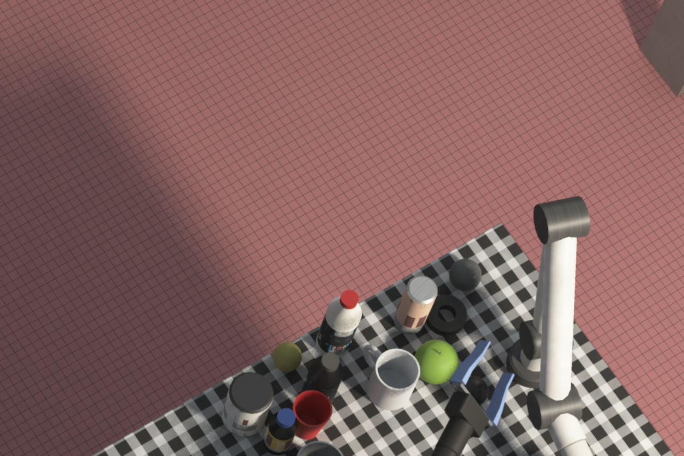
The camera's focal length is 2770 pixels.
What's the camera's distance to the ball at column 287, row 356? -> 468 centimetres.
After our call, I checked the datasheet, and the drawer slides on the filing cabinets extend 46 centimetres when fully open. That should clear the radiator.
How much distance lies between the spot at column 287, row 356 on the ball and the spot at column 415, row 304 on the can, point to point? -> 23 centimetres.
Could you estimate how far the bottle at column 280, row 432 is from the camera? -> 457 centimetres.
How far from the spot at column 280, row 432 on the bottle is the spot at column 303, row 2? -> 174 centimetres.
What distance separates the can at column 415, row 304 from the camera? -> 467 centimetres.
